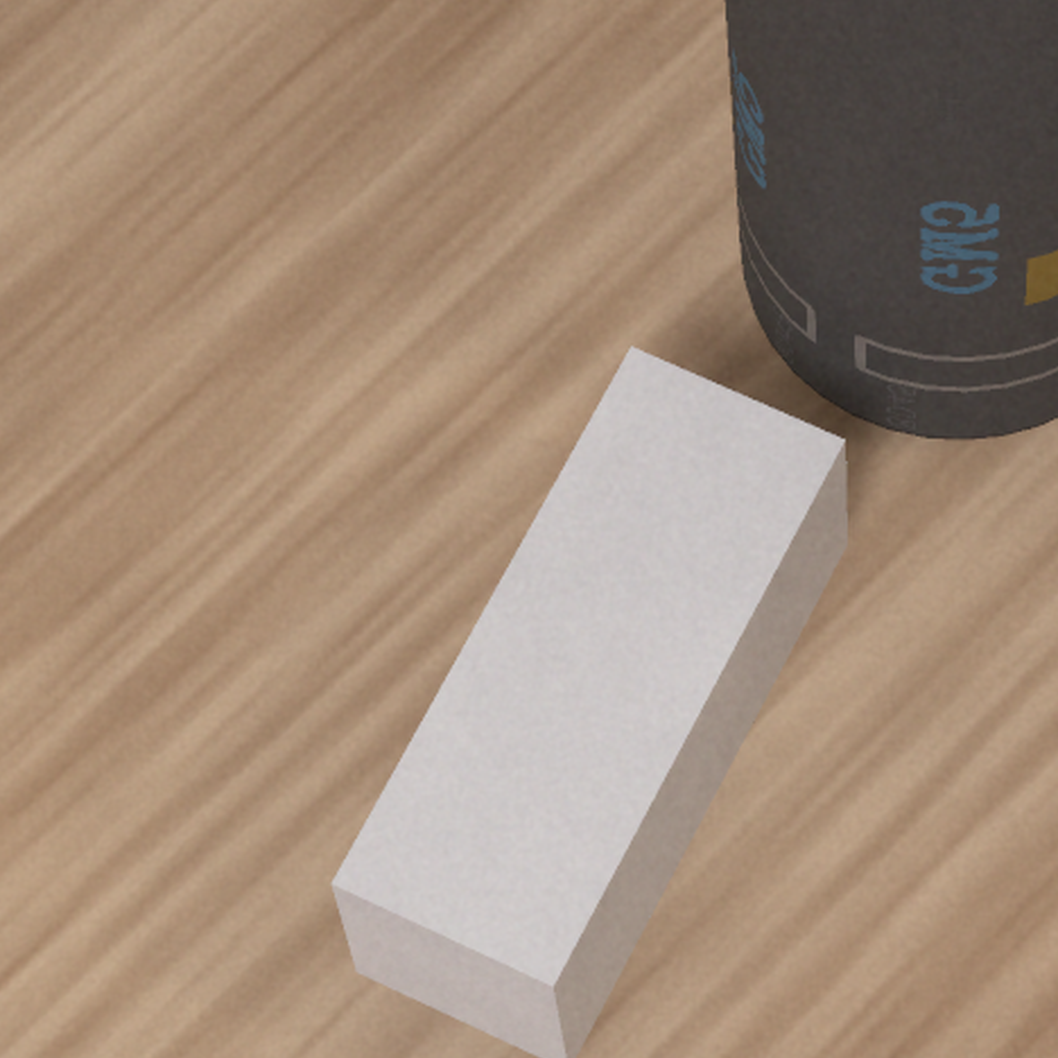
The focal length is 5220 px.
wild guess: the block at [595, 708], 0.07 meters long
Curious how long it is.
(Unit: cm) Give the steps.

Depth ≈ 59.6 cm
Edges: (434, 1007), (755, 401)
Size in pixels = √((755 − 434)² + (1007 − 401)²) = 686 px
Actual size = depth × size in pixels / focal length = 59.6 × 686 / 5220 = 7.8 cm
